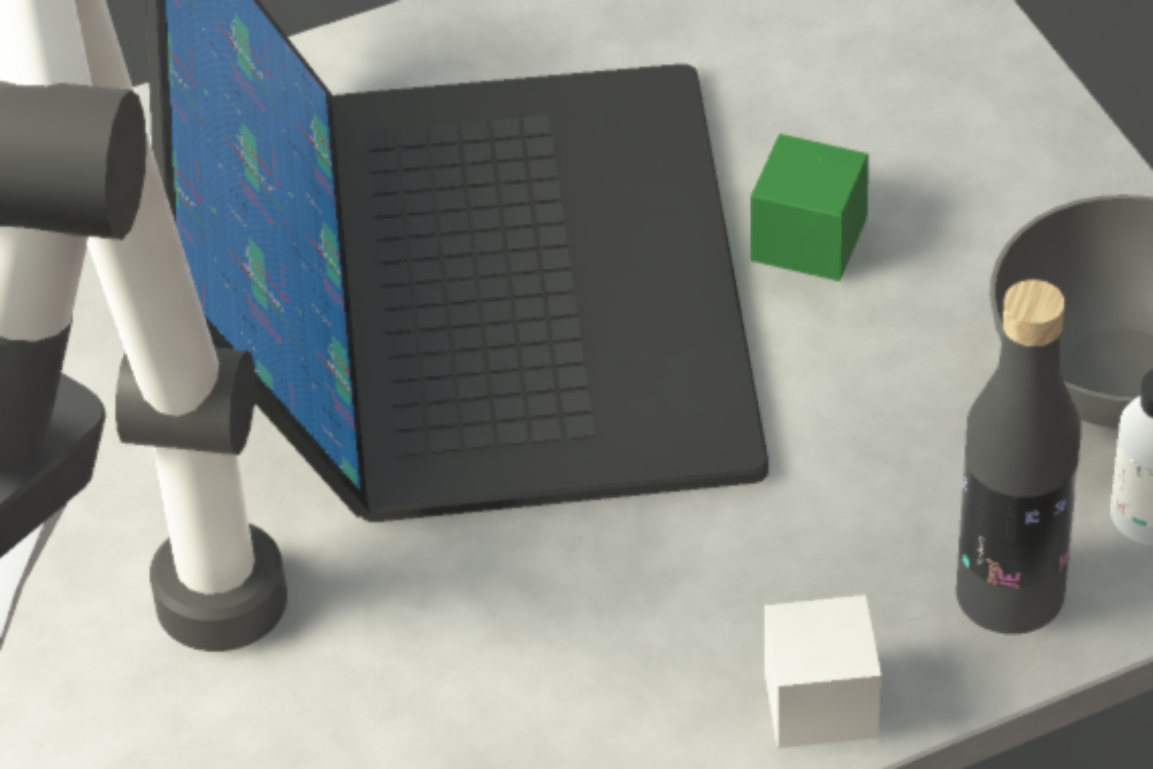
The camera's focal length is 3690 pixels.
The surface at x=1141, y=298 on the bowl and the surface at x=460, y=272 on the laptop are 0.4 m apart.
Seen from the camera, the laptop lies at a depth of 2.16 m.
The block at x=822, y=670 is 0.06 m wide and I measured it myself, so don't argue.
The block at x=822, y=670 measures 0.06 m across.
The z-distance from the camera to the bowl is 2.19 m.
